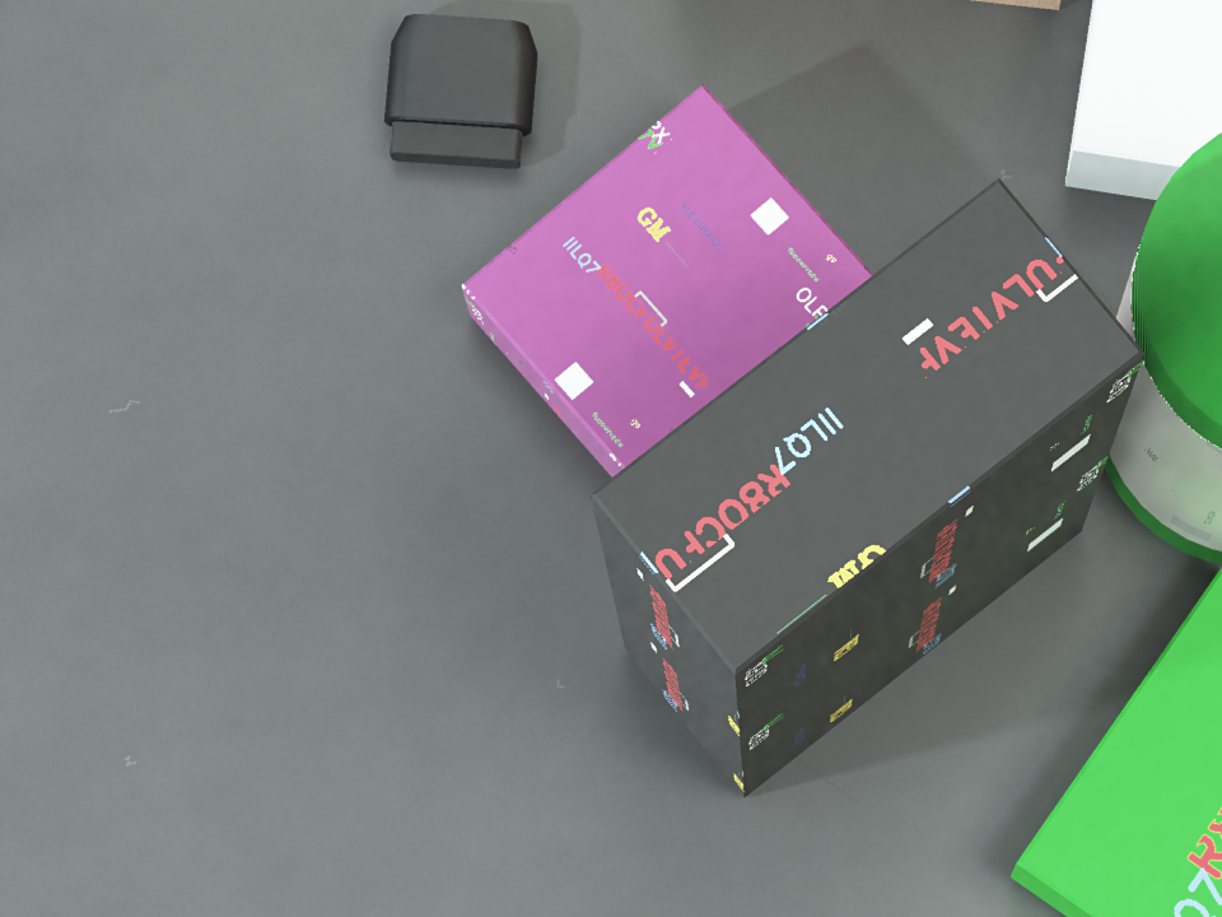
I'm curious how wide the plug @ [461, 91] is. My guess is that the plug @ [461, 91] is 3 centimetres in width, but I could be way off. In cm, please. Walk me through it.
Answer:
Distance from the camera ≈ 99.3 cm
Edge pixels: (387, 86), (533, 95)
Apparent size = sqrt((533 - 387)^2 + (95 - 86)^2) = 146 px
Focal length ≈ 4430 px
Real size = distance from the camera * apparent size / focal length = 99.3 * 146 / 4430 = 3.3 cm
